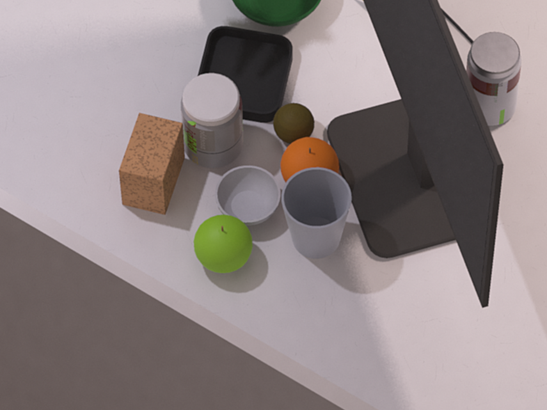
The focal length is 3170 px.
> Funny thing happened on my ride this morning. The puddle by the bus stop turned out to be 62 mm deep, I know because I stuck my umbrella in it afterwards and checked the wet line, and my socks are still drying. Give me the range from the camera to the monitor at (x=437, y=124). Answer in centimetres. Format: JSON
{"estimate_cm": 383}
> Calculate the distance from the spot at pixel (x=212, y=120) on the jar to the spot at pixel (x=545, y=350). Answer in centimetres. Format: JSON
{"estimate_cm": 51}
